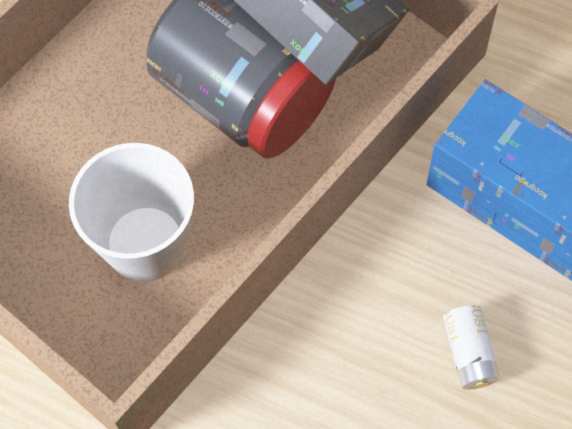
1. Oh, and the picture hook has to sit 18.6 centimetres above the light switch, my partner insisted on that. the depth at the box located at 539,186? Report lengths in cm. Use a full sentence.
The distance from the camera to the box located at 539,186 is 85.1 centimetres.
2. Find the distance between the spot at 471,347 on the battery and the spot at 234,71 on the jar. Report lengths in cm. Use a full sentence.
The direct distance between the spot at 471,347 on the battery and the spot at 234,71 on the jar works out to 23.8 centimetres.
